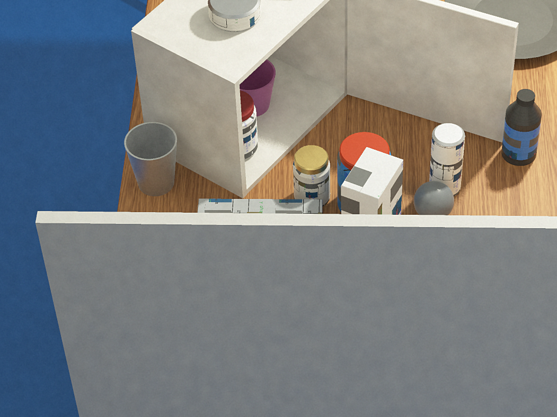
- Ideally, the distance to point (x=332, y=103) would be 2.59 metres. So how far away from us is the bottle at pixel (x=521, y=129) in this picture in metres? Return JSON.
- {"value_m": 2.62}
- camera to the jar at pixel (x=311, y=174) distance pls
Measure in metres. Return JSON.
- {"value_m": 2.57}
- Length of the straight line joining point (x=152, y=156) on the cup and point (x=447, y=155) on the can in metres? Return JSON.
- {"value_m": 0.5}
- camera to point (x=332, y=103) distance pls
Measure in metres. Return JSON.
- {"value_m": 2.78}
